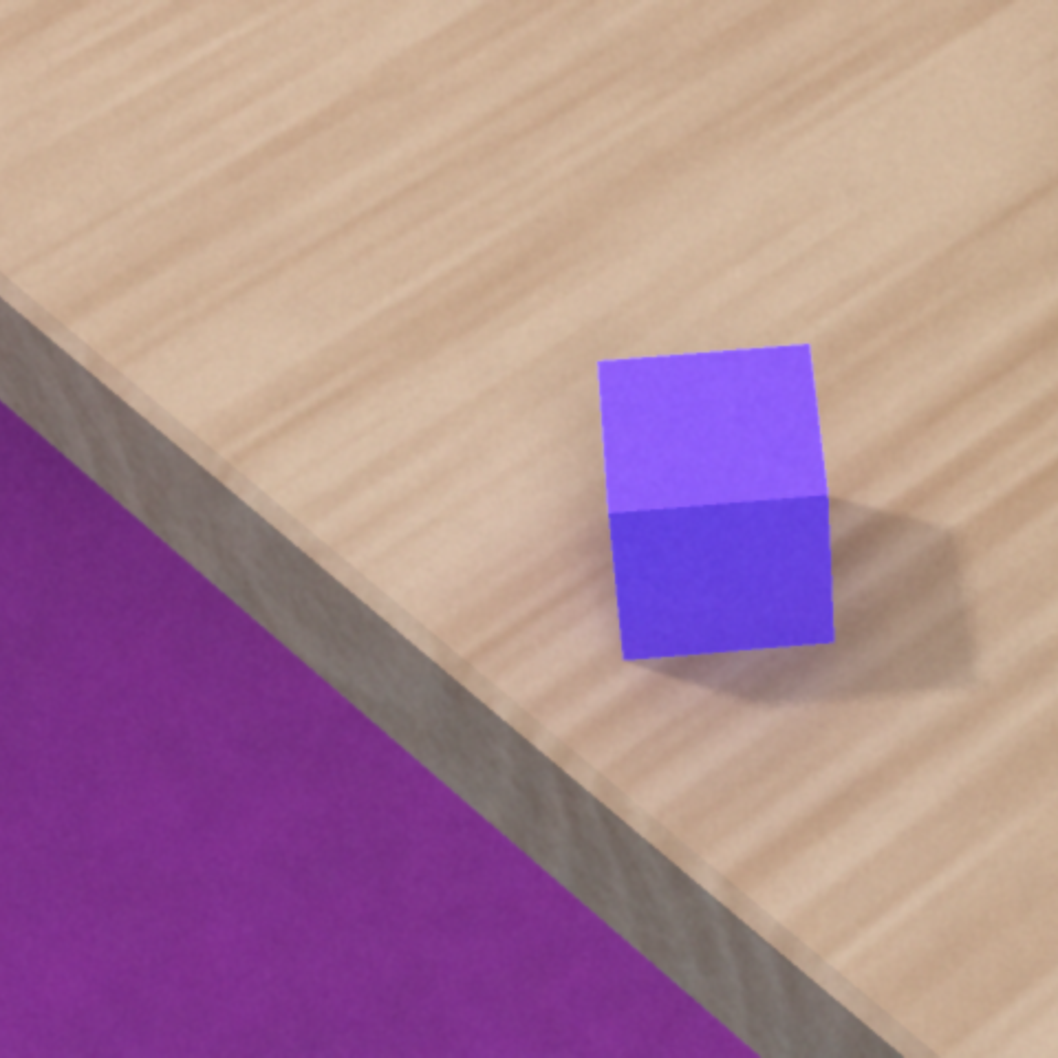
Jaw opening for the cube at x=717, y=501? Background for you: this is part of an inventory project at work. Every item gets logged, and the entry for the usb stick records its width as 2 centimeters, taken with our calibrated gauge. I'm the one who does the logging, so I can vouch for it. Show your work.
Distance from the camera ≈ 49.4 cm
Edge pixels: (608, 511), (828, 492)
Size in pixels = sqrt((828 - 608)^2 + (511 - 492)^2) = 221 px
Focal length ≈ 4070 px
Physical size = distance from the camera * size in pixels / focal length = 49.4 * 221 / 4070 = 2.7 cm
